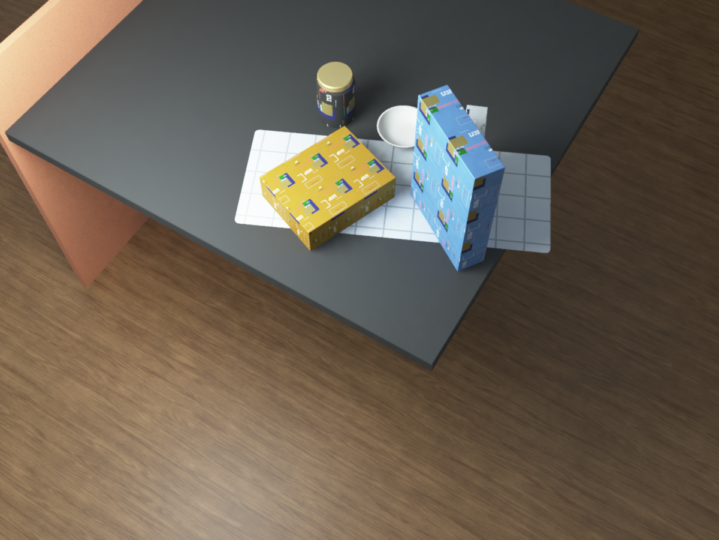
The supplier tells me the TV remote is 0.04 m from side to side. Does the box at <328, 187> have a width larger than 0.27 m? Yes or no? No
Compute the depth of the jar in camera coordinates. Approximately 1.71 m
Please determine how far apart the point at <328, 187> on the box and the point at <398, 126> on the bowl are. Approximately 0.25 m
